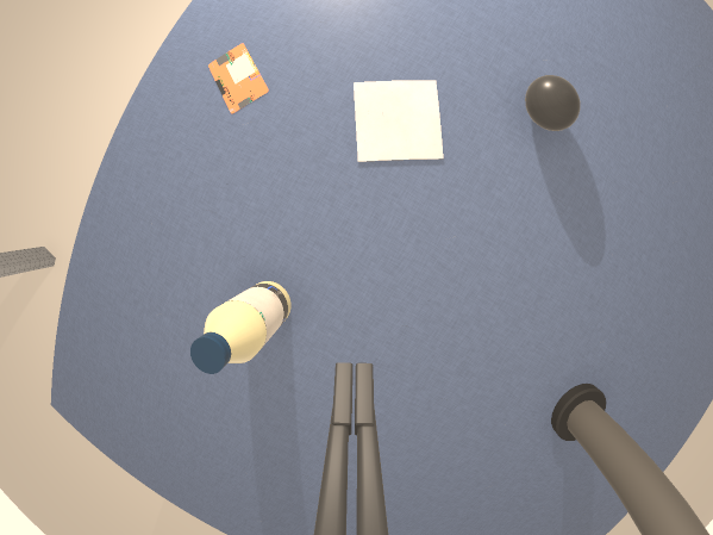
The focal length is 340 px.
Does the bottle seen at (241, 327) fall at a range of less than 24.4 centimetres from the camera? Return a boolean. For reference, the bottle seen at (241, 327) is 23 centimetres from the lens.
true
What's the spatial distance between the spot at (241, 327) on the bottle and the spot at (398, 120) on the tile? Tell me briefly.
Straight line: 23.5 centimetres.
